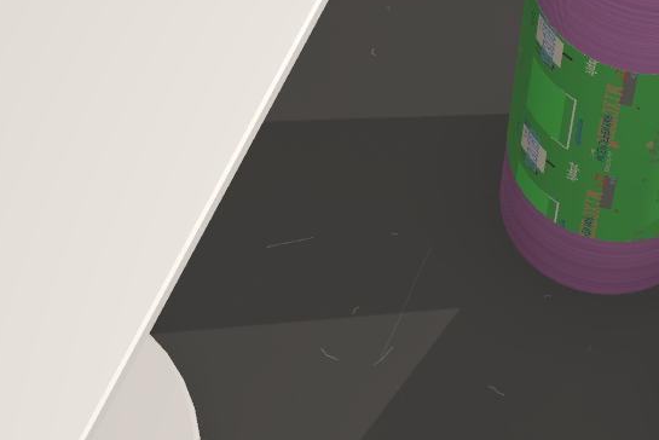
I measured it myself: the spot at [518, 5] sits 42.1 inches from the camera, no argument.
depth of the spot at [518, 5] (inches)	42.1
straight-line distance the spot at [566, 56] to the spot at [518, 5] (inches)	7.1
